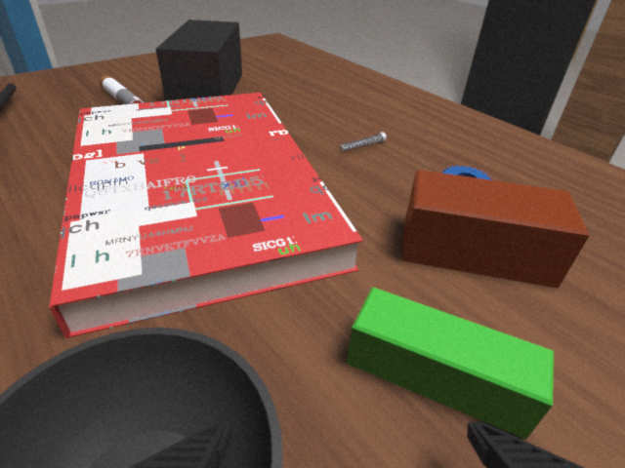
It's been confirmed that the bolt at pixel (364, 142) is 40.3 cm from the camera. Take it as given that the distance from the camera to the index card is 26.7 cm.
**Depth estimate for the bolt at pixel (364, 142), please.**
40.3 cm.

